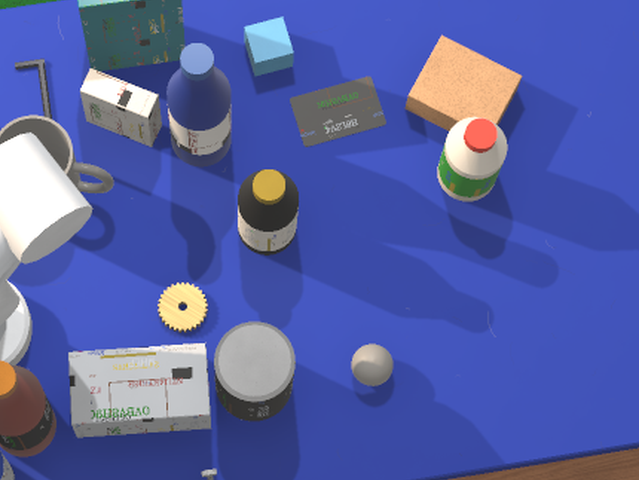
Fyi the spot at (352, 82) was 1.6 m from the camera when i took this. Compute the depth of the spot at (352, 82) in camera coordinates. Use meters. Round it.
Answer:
1.6 m
